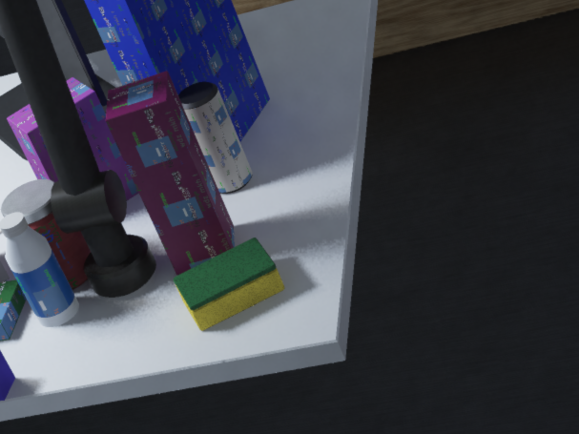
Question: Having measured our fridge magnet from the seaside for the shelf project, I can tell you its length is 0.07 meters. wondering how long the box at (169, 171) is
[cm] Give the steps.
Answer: Depth ≈ 179.6 cm
Edges: (131, 83), (206, 259)
Apparent size = √((206 - 131)² + (259 - 83)²) = 191 px
Focal length ≈ 1600 px
Real size = depth · apparent size / focal length = 179.6 · 191 / 1600 = 21.4 cm
